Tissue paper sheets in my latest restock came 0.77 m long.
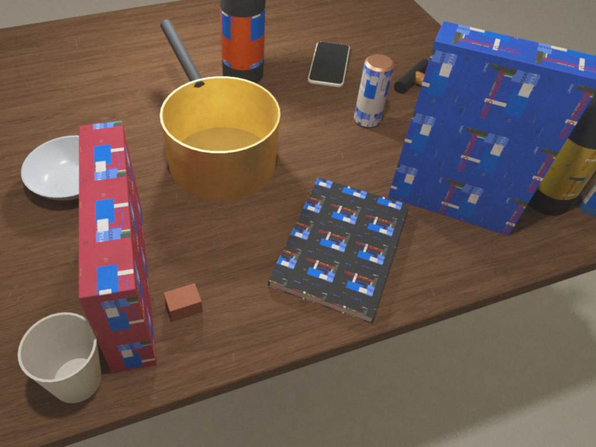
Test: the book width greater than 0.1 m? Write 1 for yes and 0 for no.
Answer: 1
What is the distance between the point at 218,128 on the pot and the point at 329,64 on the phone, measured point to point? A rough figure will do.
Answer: Looks like 0.32 m.
